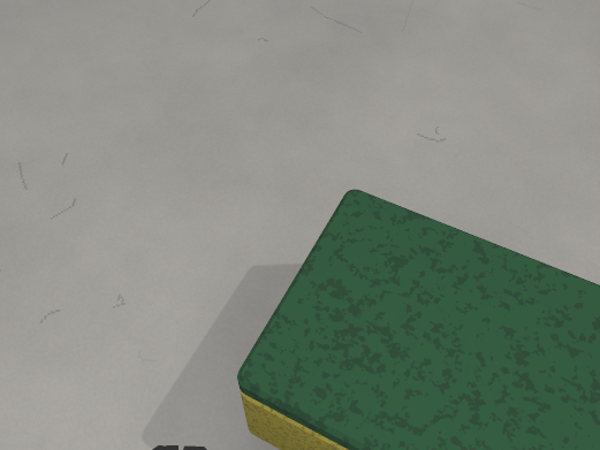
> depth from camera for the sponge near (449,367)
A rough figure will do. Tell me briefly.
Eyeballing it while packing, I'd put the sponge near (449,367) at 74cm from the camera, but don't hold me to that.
Roughly 13cm.
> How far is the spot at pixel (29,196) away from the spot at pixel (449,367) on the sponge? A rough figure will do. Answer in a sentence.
It's about 15cm.
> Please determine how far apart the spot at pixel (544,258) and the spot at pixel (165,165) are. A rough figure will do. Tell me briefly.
Estimated: 12cm.
